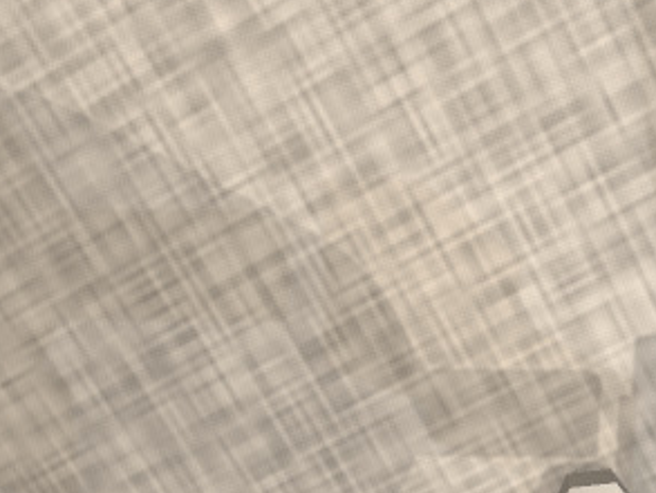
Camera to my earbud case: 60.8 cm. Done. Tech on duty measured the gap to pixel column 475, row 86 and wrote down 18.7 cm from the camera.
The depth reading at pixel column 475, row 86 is 18.7 cm.
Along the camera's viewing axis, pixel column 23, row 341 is 20.8 cm out.
